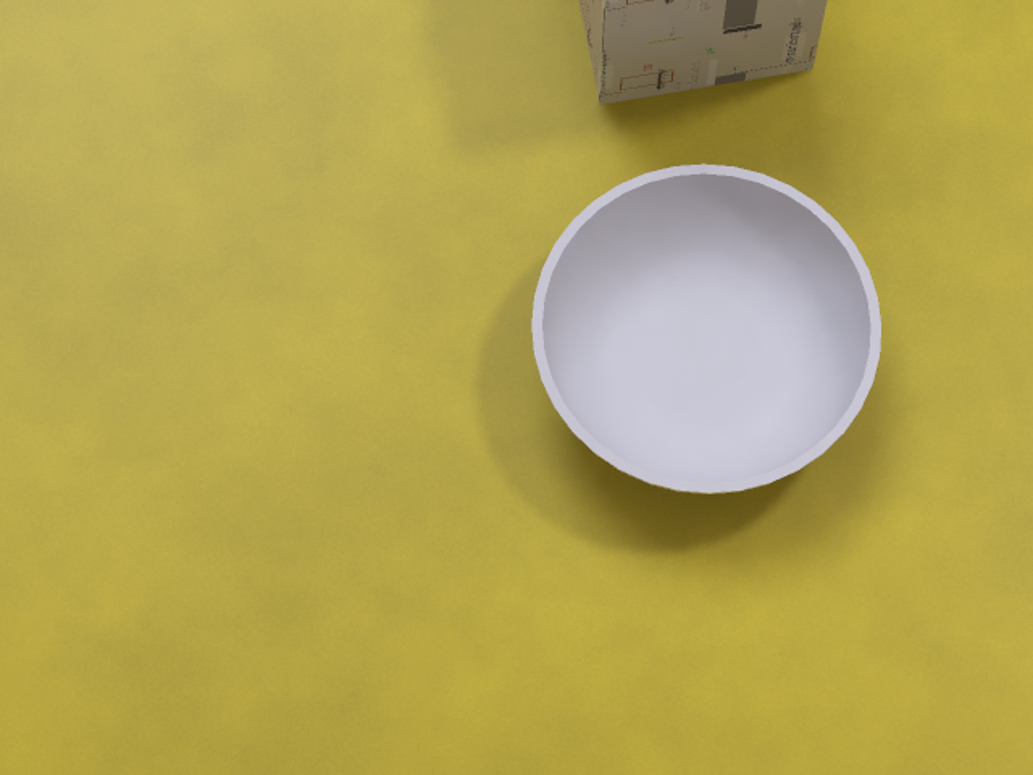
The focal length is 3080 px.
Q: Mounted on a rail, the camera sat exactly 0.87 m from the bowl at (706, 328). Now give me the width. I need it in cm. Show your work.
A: Depth ≈ 87.0 cm (from the question)
Endpoints: (586, 207), (827, 448)
Apparent size = √((827 − 586)² + (448 − 207)²) = 341 px
Physical size = depth × apparent size / focal length = 87.0 × 341 / 3080 = 9.6 cm
